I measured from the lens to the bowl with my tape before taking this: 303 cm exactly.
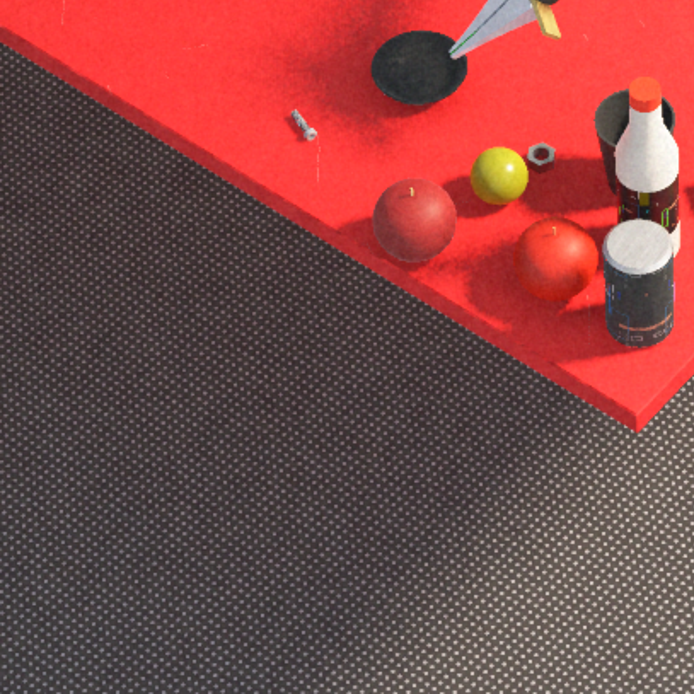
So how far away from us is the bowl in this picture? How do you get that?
Depth ≈ 303.0 cm (given)
No estimate is needed, so the answer is 303.0 cm.
